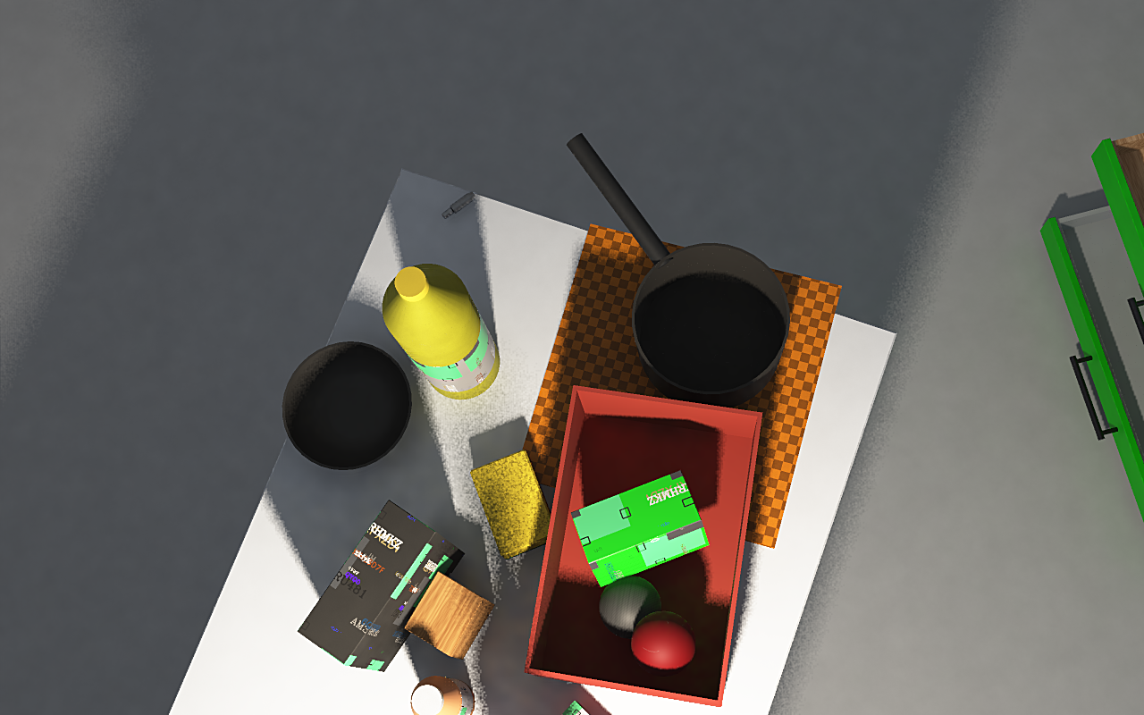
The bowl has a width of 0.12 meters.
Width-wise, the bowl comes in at 0.12 meters.
